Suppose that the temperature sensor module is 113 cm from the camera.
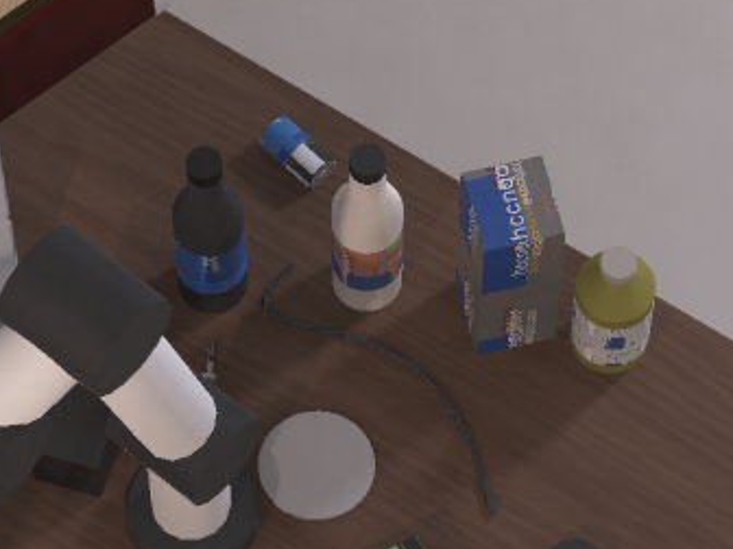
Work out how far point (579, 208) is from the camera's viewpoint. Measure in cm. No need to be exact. 460
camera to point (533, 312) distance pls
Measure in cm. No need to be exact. 362
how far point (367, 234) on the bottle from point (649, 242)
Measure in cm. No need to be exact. 107
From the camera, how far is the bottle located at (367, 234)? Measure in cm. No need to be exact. 356
